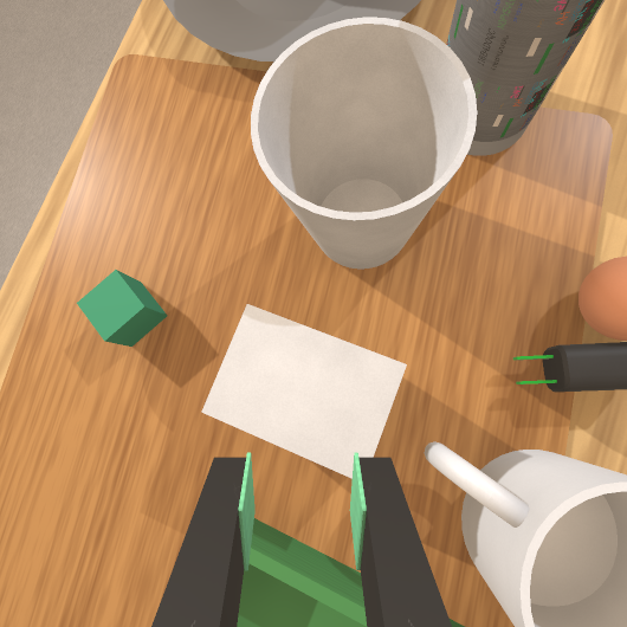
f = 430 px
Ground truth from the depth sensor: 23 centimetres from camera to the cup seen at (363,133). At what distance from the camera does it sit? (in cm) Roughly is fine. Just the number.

23

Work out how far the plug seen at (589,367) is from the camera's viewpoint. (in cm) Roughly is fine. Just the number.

21

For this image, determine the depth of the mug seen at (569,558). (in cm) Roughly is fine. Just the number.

22

